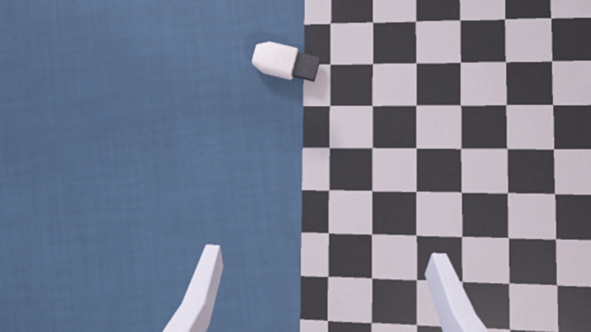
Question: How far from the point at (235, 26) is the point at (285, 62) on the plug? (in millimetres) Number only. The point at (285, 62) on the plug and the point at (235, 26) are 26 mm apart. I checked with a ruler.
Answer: 26

